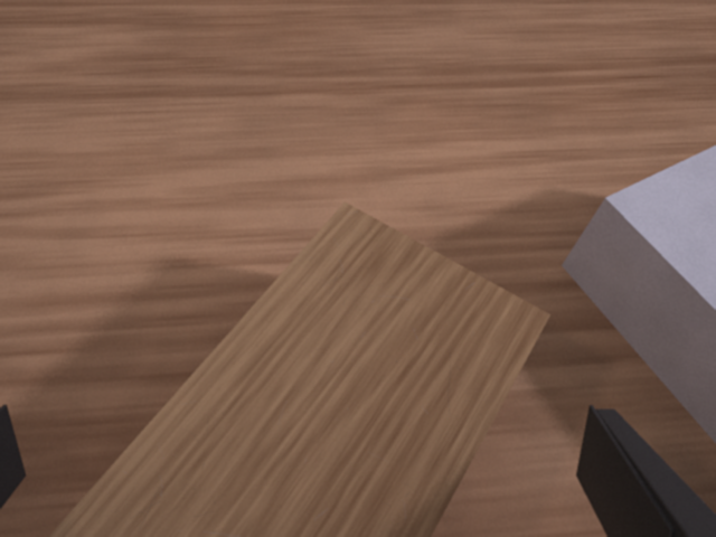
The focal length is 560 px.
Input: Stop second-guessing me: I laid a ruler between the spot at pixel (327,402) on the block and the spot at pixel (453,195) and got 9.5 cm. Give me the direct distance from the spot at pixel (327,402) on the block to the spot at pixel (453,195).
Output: 9.5 cm
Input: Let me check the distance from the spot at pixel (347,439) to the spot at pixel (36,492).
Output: Approx. 7.8 cm
